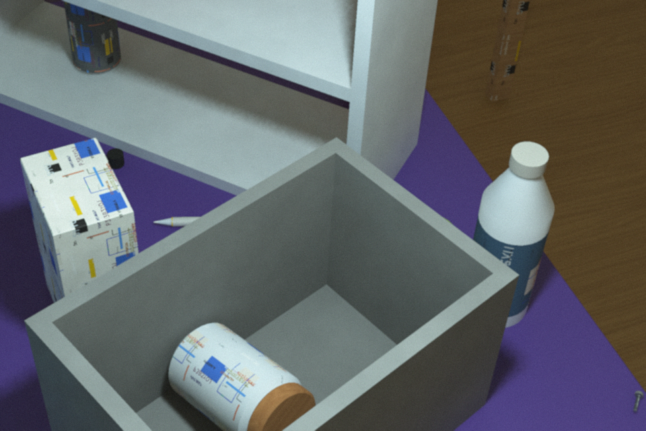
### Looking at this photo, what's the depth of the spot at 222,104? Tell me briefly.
The spot at 222,104 is at a depth of 117 cm.

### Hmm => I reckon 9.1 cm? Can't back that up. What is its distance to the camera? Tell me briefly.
The depth at the spot at 222,104 is 117 cm.

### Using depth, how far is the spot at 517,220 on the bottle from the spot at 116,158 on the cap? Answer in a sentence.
From the spot at 517,220 on the bottle to the spot at 116,158 on the cap it is 43.1 cm.

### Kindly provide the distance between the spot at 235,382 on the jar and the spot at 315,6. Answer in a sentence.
Measured point to point, the spot at 235,382 on the jar and the spot at 315,6 are 37.2 cm apart.

